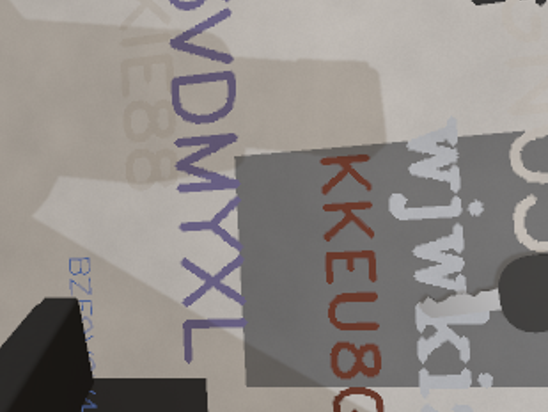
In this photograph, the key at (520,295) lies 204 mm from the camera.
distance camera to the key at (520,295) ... 204 mm
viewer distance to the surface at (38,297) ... 268 mm
